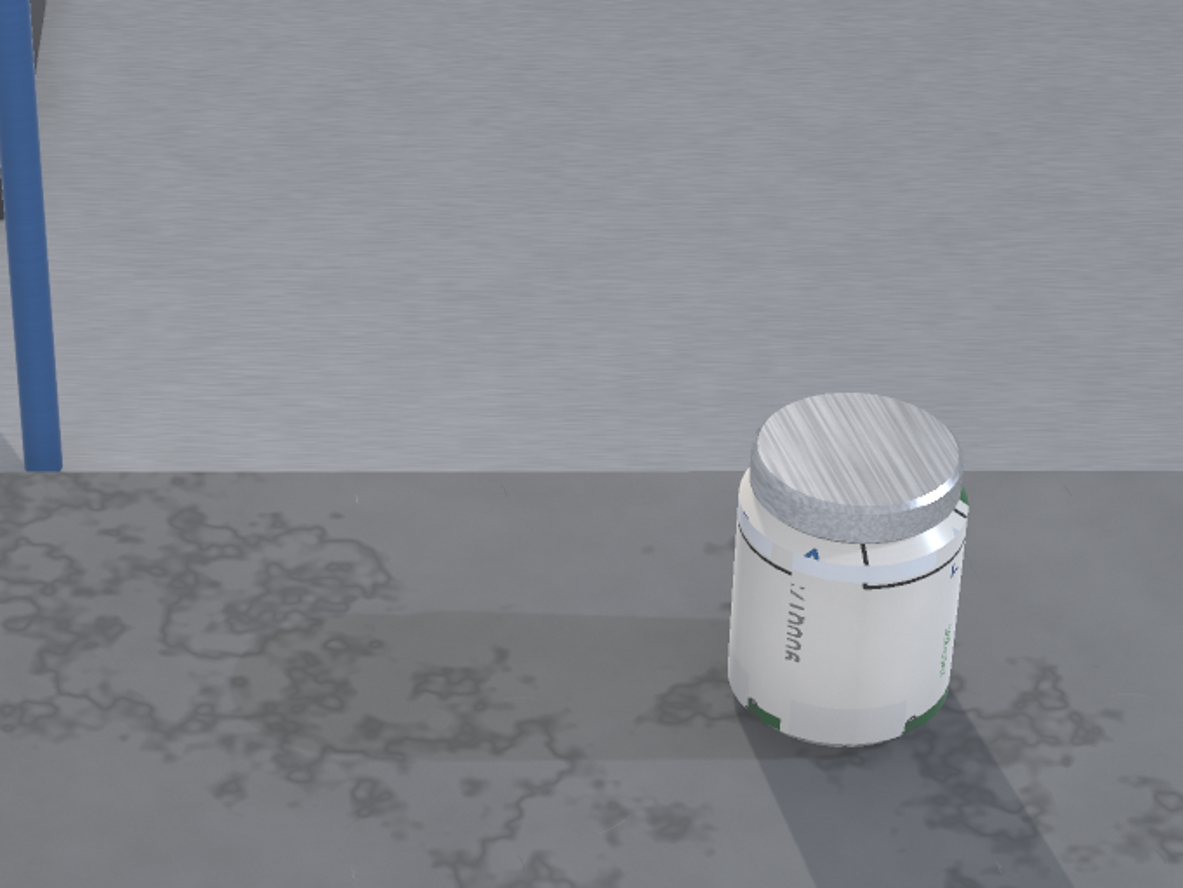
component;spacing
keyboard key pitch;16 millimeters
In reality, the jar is 74 millimeters wide.
